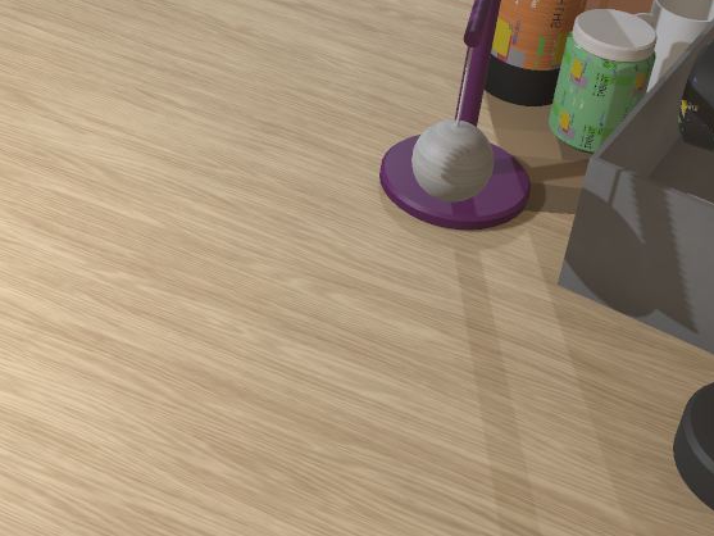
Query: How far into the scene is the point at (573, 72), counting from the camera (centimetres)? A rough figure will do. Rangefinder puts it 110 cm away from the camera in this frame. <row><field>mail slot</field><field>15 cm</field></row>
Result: 110 cm
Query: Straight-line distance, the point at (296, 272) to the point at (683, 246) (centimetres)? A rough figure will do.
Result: approx. 29 cm
